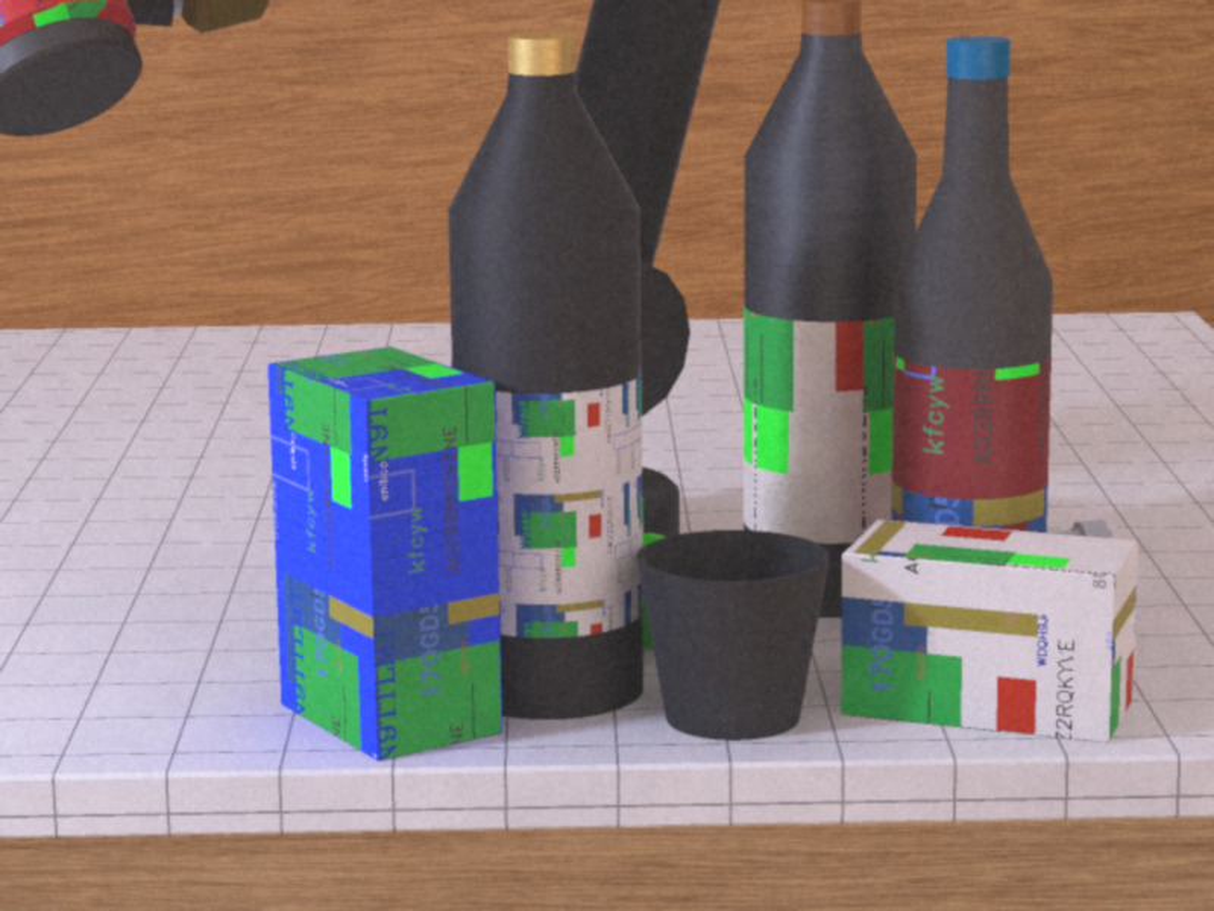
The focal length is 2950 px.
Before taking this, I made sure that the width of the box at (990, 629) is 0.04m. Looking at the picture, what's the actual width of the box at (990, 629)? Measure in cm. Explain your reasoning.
True size ≈ 4.0 cm, as given
There's nothing to calculate: the width is 4.0 cm.
